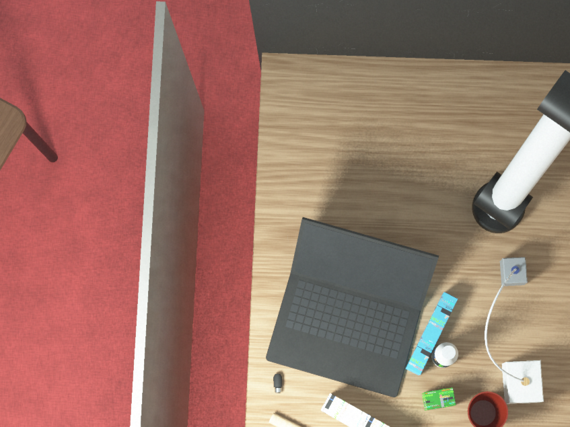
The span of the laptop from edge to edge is 1 ft.
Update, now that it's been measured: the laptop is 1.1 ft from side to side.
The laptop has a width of 1.1 ft.
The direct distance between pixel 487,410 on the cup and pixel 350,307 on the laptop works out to 1.4 ft.
